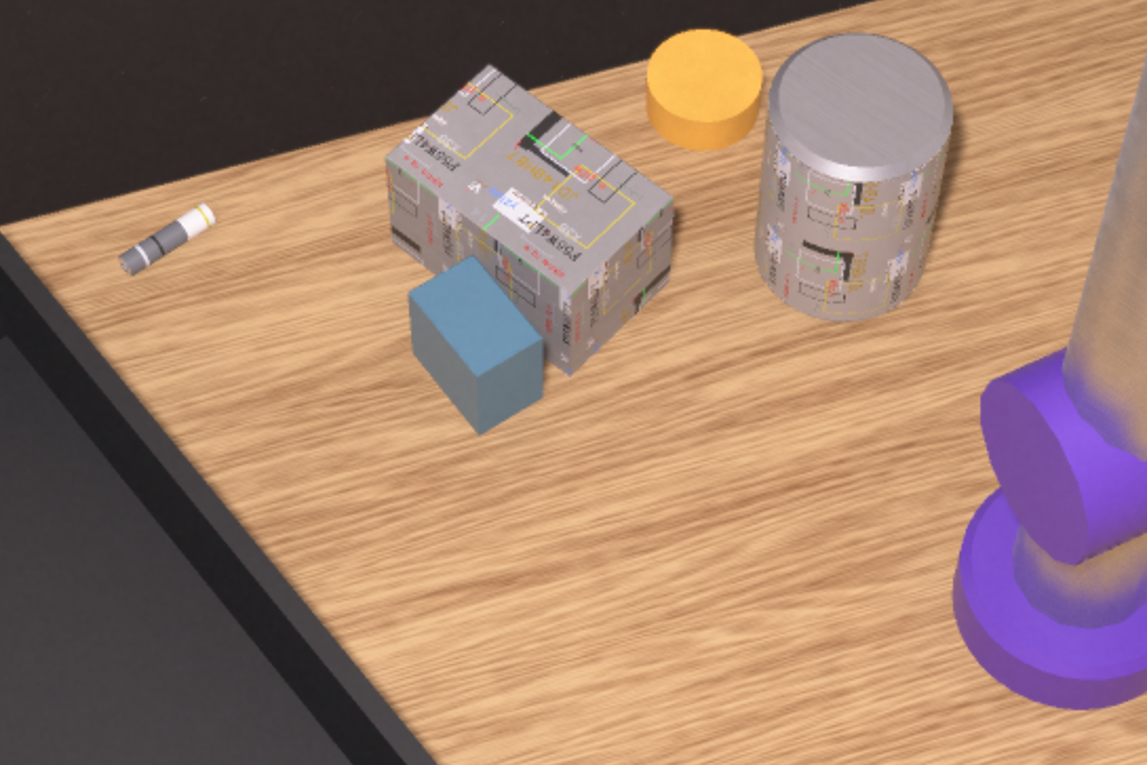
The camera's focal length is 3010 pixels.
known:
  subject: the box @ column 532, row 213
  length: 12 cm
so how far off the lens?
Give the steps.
Real size = 12.0 cm (given)
Opposite edges: (415, 131), (644, 304)
Size in the image = sqrt((644 - 415)**2 + (304 - 131)**2) = 287 px
Depth = focal length * real size / size in the image = 3010 * 12.0 / 287 = 125.9 cm
